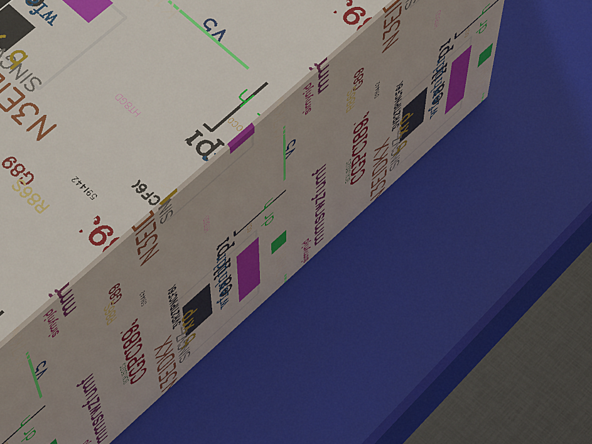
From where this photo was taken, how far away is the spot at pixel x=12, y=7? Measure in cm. 42.6
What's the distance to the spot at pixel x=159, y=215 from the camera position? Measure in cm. 40.6
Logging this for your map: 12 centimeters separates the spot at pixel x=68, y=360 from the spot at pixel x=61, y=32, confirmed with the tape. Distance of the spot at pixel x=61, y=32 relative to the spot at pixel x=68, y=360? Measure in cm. 12
